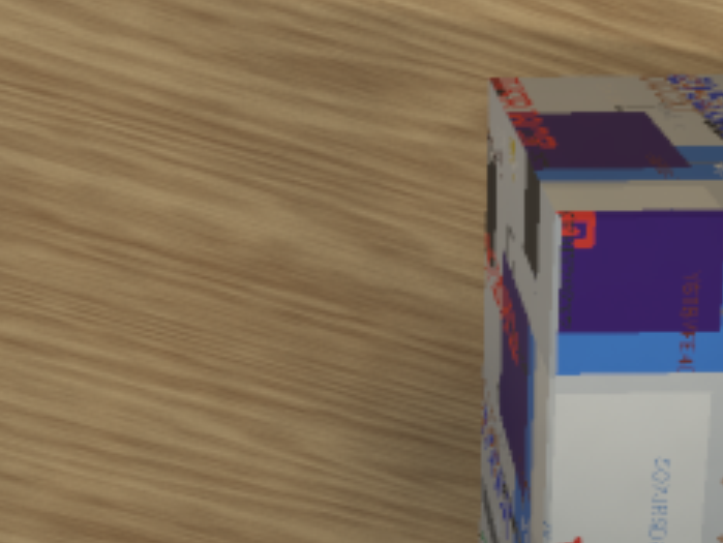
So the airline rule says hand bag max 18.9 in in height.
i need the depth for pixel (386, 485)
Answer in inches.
The depth is 11.9 in.

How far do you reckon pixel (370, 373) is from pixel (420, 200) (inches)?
Looks like 1.4 in.

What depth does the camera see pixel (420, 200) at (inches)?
Its depth is about 11.1 in.

